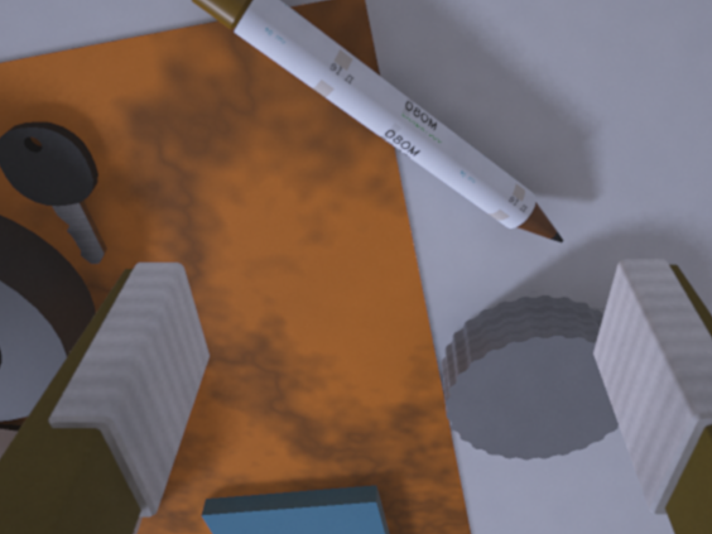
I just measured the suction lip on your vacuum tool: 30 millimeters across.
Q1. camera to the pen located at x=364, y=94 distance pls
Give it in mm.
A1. about 123 millimeters

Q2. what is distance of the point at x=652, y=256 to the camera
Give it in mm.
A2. about 158 millimeters

